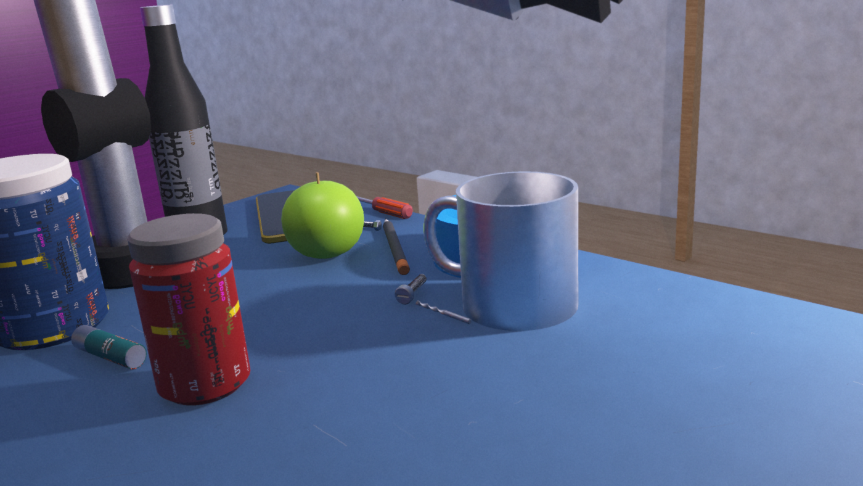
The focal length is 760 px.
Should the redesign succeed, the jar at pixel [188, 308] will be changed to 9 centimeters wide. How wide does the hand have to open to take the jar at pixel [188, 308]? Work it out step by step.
Depth ~ 47.2 cm
Endpoints: (140, 319), (238, 299)
Apparent size = sqrt((238 - 140)**2 + (319 - 299)**2) = 100 px
Physical size = depth * apparent size / focal length = 47.2 * 100 / 760 = 6.2 cm
